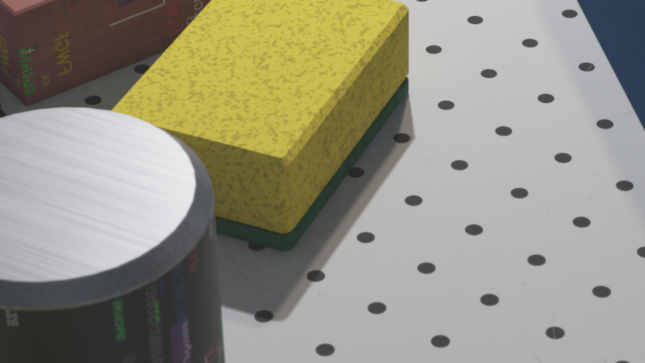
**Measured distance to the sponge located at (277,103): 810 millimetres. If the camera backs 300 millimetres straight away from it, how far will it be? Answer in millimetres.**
Going by the figure you gave, it's 1110 millimetres.

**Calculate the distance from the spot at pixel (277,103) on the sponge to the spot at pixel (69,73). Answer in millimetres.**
I get 119 millimetres.

